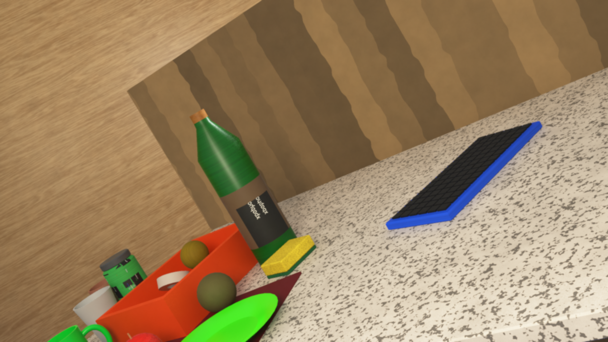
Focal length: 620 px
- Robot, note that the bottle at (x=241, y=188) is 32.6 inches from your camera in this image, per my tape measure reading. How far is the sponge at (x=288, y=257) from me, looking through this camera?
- 30.6 inches
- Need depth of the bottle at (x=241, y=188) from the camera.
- 32.6 inches
